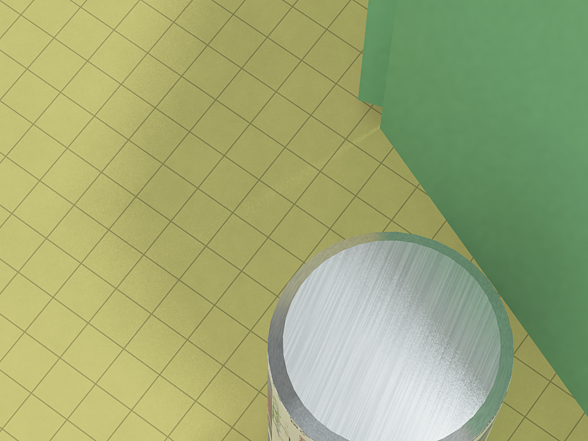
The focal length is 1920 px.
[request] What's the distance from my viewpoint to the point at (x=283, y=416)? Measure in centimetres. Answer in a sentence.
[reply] The camera is separated from the point at (x=283, y=416) by 52 cm.
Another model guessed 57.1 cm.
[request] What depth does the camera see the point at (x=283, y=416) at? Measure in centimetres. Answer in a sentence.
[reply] Measured from the camera, the point at (x=283, y=416) is 52 cm away.
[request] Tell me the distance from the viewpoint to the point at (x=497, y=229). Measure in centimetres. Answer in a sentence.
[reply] The point at (x=497, y=229) is at a depth of 60.8 cm.
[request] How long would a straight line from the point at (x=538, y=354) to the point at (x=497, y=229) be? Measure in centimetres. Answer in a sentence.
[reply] A straight line from the point at (x=538, y=354) to the point at (x=497, y=229) would be 5.4 cm long.
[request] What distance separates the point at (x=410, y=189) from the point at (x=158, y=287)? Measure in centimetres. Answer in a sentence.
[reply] The Euclidean distance from the point at (x=410, y=189) to the point at (x=158, y=287) measures 9.3 cm.
